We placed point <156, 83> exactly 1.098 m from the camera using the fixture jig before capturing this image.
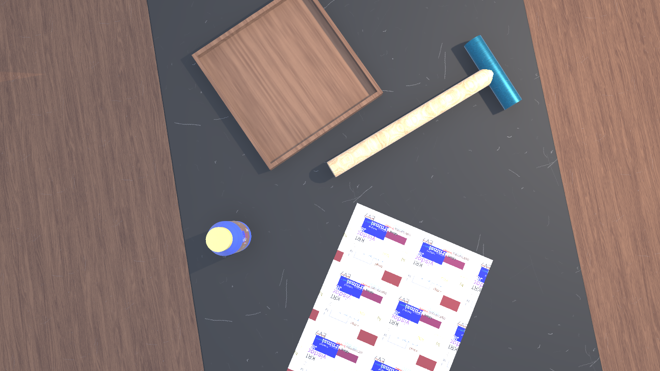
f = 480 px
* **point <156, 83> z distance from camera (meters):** 1.098
